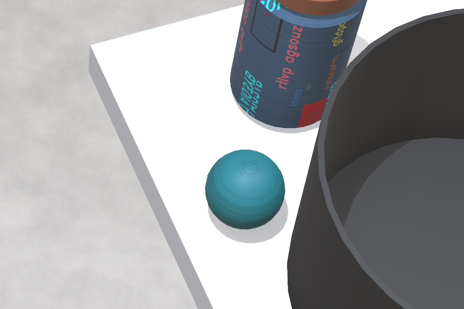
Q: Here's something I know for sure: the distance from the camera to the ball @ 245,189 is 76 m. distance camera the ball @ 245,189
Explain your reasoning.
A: 76 m can't be right, so I'll go by the picture.
True span ≈ 4.2 cm
Opposite edges: (217, 217), (273, 161)
Apparent span = sqrt((273 - 217)^2 + (217 - 161)^2) = 79 px
Focal length ≈ 1440 px
Depth = focal length * true span / apparent span = 1440 * 4.2 / 79 = 76.6 cm
